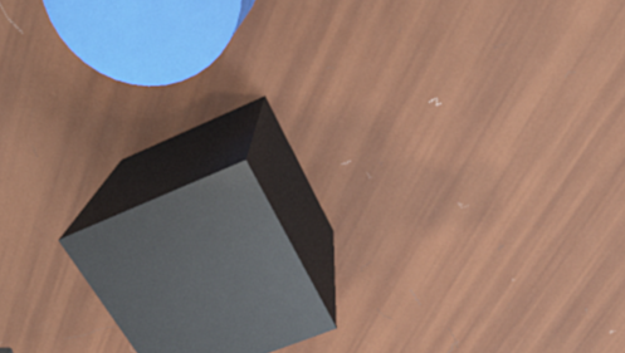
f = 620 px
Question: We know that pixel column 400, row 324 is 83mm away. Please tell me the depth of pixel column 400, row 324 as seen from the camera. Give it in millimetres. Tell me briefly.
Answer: In camera coordinates, pixel column 400, row 324 has a depth of 83mm.

